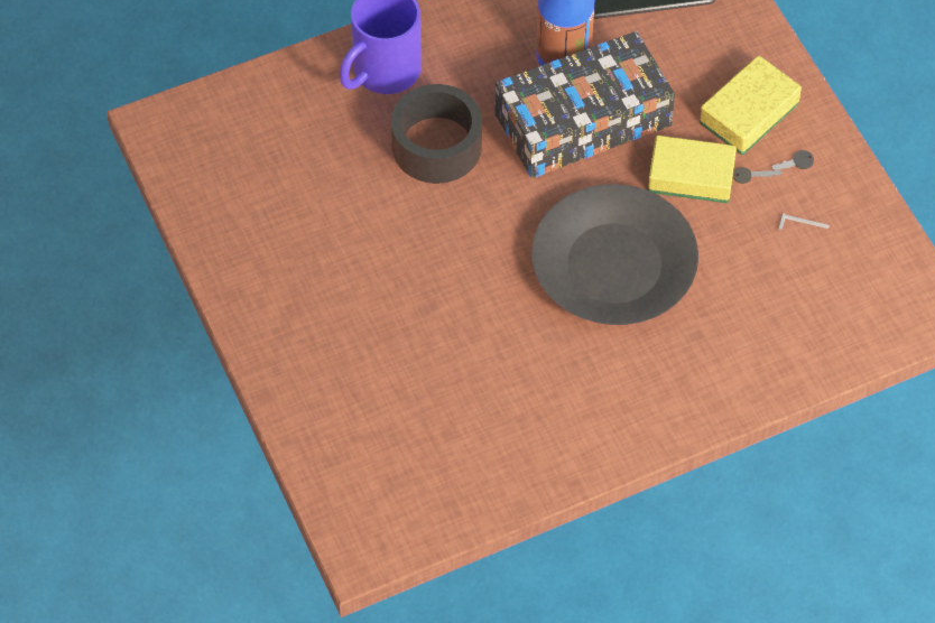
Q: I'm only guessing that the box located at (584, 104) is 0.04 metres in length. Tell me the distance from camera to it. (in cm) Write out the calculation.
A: True size ≈ 18.2 cm
Endpoints: (506, 133), (663, 74)
Apparent size = √((663 − 506)² + (133 − 74)²) = 168 px
Focal length ≈ 2900 px
Distance = focal length × true size ÷ apparent size = 2900 × 18.2 ÷ 168 = 314.2 cm
